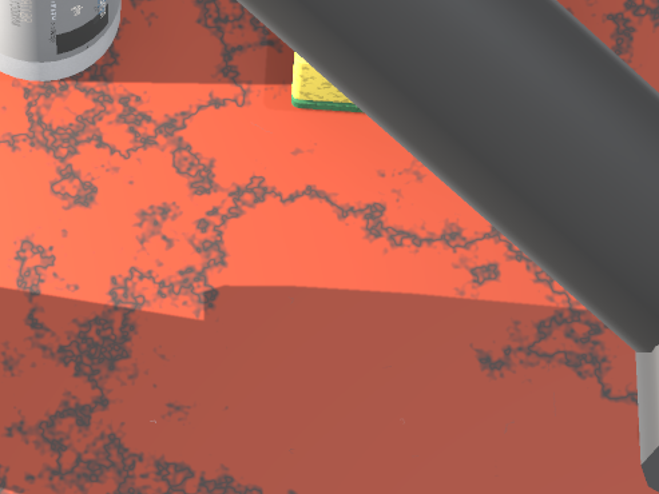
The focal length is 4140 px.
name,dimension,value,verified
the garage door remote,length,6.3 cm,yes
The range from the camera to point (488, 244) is 146.5 cm.
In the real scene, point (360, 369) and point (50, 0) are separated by 16.8 cm, point to point.
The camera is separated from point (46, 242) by 145.8 cm.
